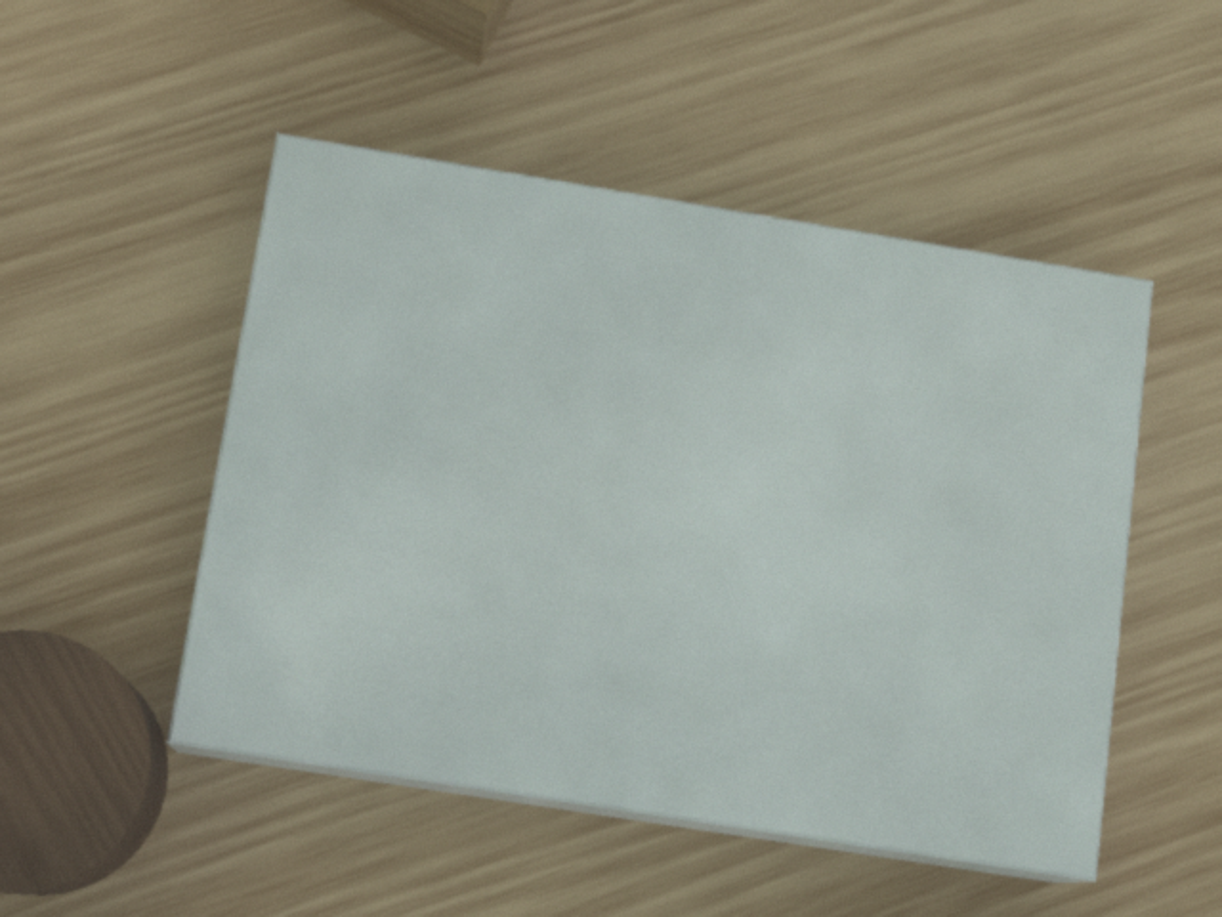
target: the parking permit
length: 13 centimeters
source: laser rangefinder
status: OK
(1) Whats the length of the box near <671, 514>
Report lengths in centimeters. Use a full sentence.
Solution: The true length of the box near <671, 514>, not its pixel size, is 20.9 centimeters.
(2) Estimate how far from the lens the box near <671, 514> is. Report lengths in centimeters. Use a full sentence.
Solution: Relative to the camera, the box near <671, 514> sits at a depth of 52.5 centimeters.
